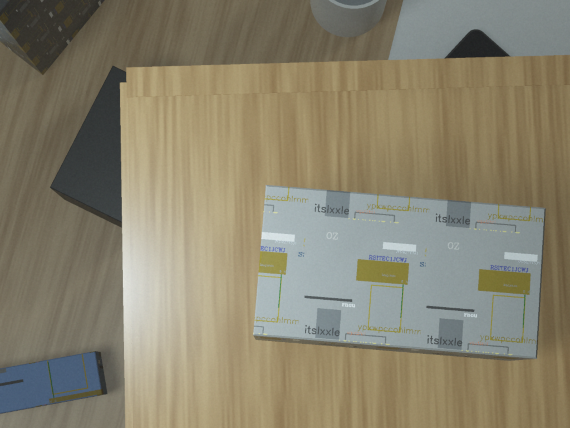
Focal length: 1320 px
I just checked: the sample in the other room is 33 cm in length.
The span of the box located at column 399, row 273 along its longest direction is 13 cm.
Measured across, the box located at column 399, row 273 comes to 7.3 cm.
